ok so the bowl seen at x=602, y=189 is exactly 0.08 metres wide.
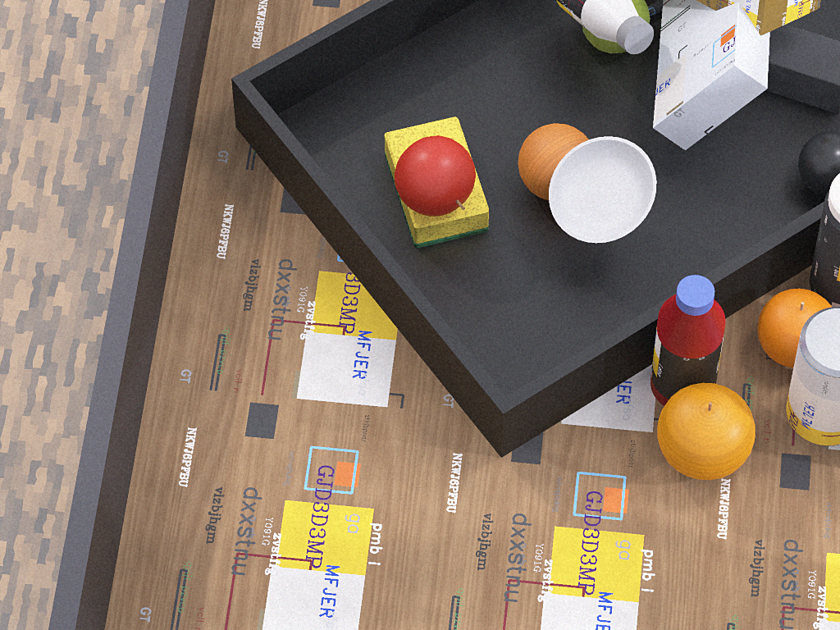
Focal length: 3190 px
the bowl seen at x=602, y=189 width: 0.08 metres.
